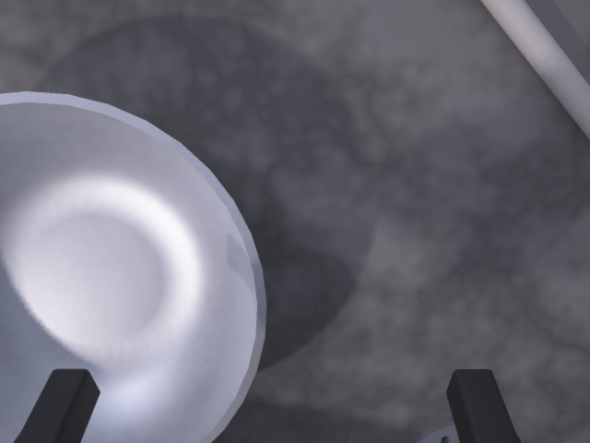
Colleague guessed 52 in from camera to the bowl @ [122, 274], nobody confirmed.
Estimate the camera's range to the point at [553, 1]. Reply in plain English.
6.6 in, roughly.
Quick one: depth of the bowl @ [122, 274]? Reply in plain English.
Around 6.6 in.
